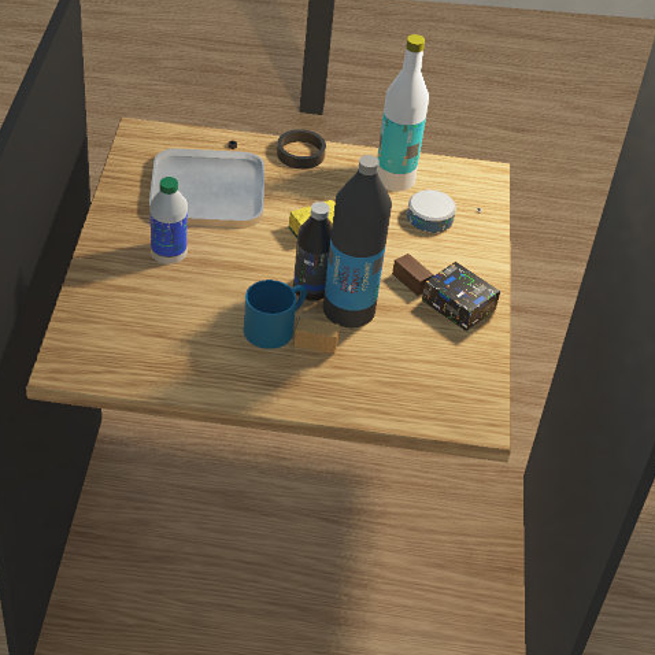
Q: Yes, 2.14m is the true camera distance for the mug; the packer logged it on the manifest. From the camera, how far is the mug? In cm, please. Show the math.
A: Distance from the camera ≈ 214.0 cm (given)
No estimate is needed, so the answer is 214.0 cm.
